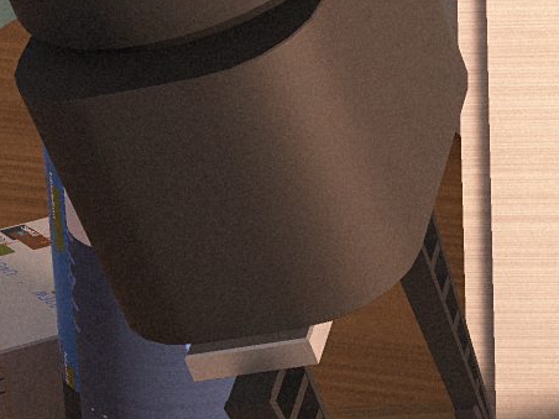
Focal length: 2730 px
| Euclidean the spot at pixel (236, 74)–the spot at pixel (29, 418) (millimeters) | 414 |
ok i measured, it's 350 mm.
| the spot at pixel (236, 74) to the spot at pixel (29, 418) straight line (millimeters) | 350 |
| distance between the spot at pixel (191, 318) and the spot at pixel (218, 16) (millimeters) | 48 |
